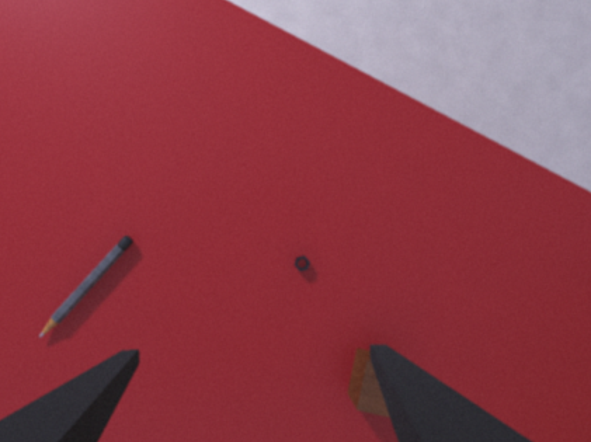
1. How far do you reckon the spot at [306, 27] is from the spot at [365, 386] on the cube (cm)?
roughly 107.7 cm
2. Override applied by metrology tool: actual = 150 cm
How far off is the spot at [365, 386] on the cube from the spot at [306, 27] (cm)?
150 cm
